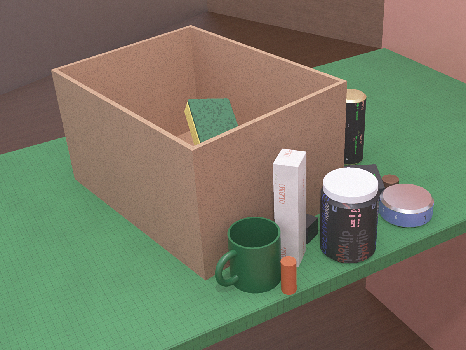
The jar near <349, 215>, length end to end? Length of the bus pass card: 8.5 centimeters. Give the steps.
Distance from the camera ≈ 95.9 cm
Opposite edges: (348, 263), (350, 167)
Size in pixels = √((350 − 348)² + (263 − 167)²) = 96 px
Focal length ≈ 650 px
True size = distance from the camera × size in pixels ÷ focal length = 95.9 × 96 ÷ 650 = 14.2 cm
